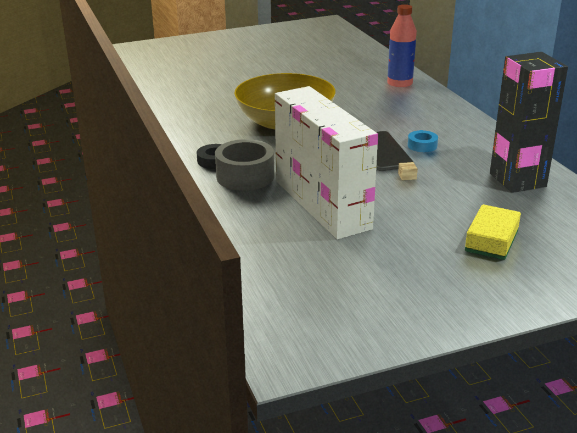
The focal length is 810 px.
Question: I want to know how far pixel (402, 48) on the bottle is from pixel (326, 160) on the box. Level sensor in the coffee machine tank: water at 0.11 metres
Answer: about 0.61 metres

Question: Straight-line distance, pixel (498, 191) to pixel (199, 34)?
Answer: about 1.02 metres

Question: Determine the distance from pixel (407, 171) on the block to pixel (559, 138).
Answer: about 1.54 metres

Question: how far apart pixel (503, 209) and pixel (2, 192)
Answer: about 2.29 metres

